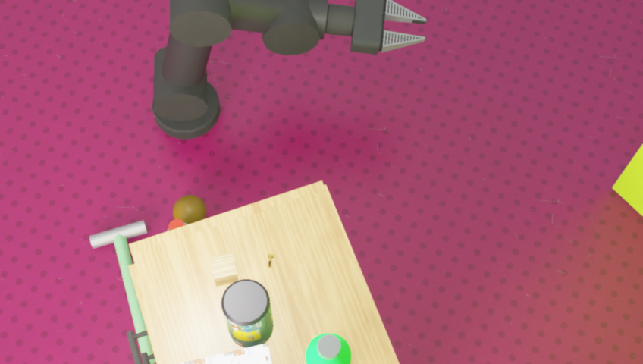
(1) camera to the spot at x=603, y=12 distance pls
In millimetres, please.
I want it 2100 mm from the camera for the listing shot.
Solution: Around 2054 mm
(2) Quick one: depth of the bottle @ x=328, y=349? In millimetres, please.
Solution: Around 1150 mm
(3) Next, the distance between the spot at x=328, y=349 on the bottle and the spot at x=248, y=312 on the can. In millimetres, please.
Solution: Around 125 mm
